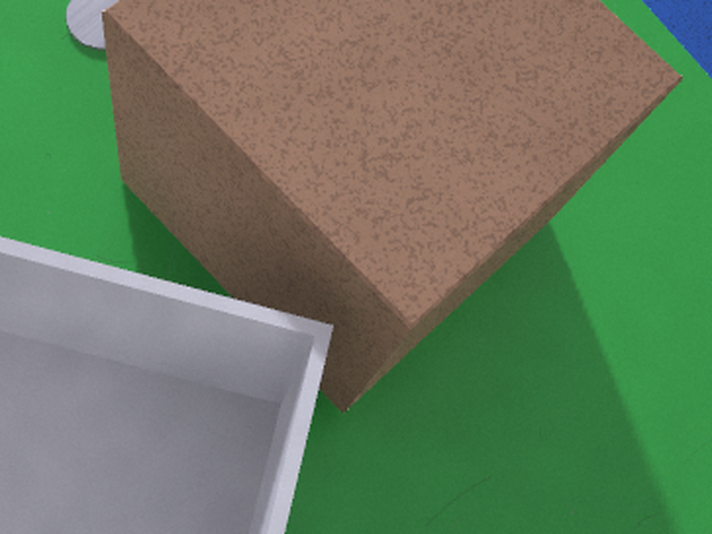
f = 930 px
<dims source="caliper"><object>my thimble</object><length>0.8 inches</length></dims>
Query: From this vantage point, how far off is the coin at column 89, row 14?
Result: 11.8 inches.
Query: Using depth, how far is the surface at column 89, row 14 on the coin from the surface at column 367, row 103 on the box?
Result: 5.2 inches.
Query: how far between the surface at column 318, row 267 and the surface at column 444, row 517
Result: 3.8 inches.
